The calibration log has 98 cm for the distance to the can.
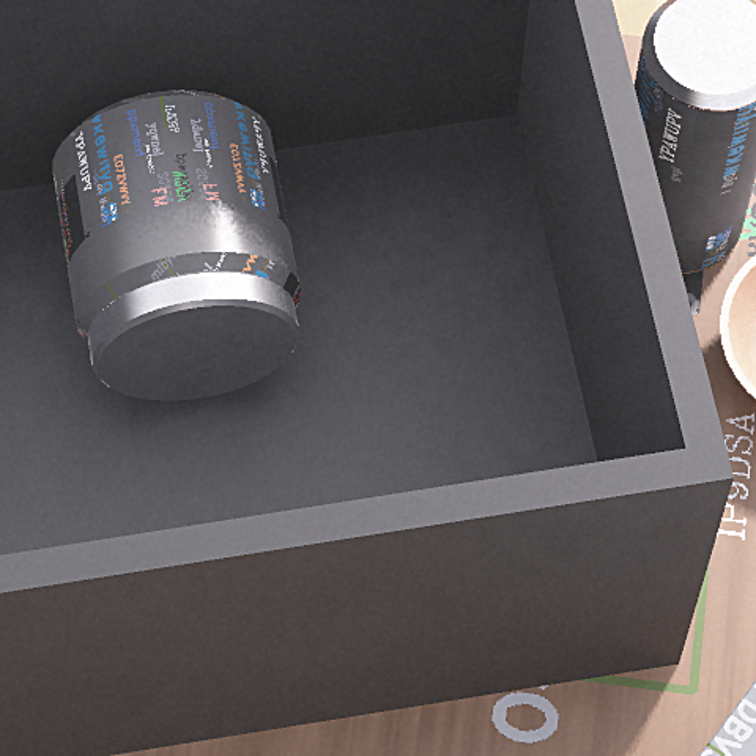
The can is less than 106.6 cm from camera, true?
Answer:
Yes
